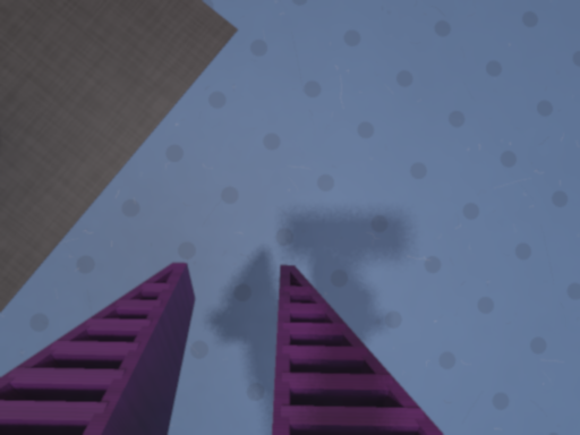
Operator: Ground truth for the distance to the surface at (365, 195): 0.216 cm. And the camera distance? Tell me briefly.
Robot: I think there's been a mix-up: it looks like 0.216 m, not 0.216 cm.
